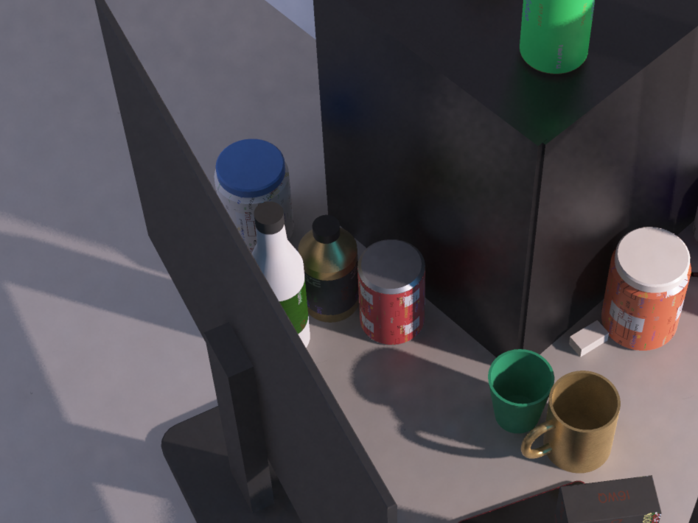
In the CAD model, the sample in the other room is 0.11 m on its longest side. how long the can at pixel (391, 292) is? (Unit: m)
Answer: 0.12 m.
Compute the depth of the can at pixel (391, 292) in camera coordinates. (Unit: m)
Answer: 1.65 m.
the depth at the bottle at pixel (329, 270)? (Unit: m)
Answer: 1.67 m.
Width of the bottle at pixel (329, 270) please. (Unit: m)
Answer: 0.06 m.
